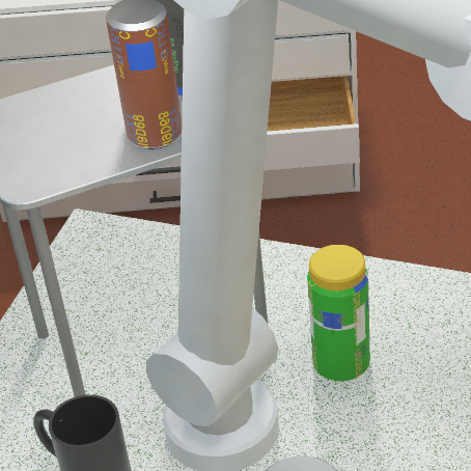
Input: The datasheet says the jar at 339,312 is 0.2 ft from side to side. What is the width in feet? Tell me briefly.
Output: 0.2 ft
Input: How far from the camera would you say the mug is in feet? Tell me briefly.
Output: 4.1 ft.
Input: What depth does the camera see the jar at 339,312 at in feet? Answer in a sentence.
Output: It's 4.4 ft away.
